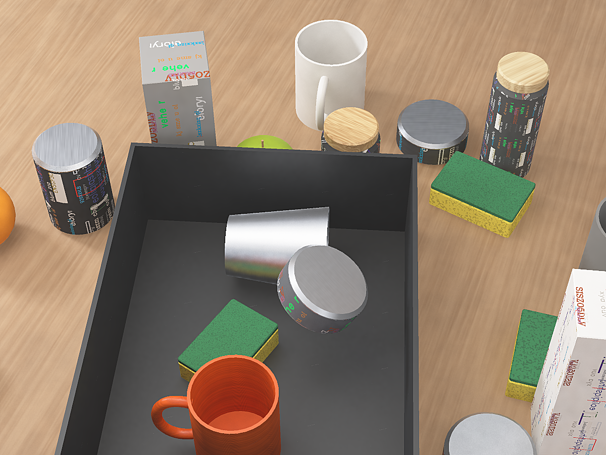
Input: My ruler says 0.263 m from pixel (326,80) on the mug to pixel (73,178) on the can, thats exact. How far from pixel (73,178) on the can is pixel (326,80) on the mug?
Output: 0.263 m.
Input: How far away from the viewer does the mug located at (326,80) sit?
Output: 1.022 m.
